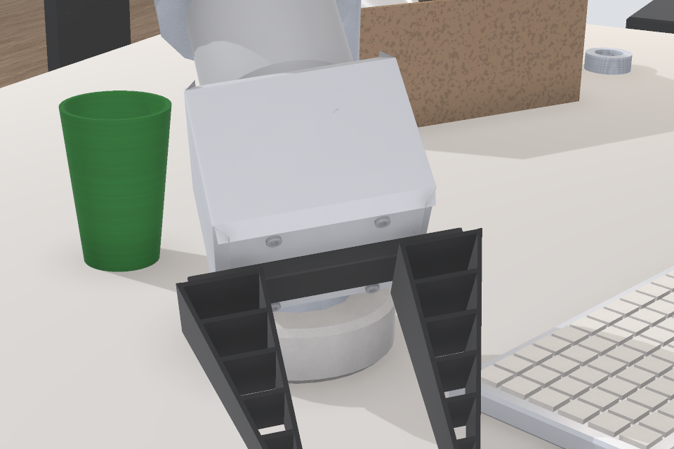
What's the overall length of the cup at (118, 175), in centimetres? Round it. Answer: 13
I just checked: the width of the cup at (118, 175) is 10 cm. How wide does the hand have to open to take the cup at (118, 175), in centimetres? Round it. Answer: 10
